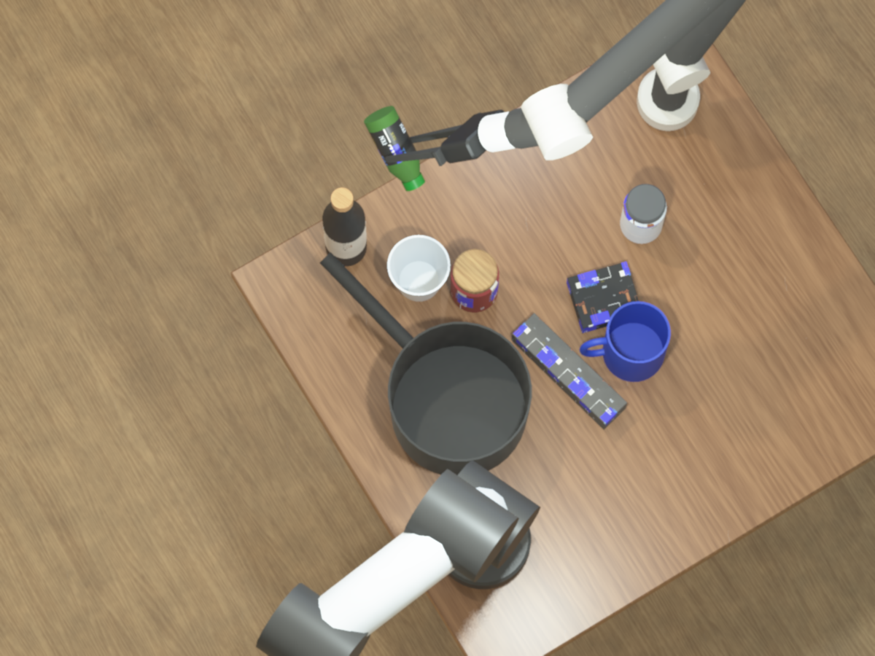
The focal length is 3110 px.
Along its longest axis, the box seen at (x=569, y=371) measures 19 centimeters.
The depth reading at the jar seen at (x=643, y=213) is 439 centimeters.
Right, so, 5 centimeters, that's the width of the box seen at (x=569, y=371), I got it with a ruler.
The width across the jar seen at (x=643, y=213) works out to 6 centimeters.
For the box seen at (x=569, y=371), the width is 5 centimeters.
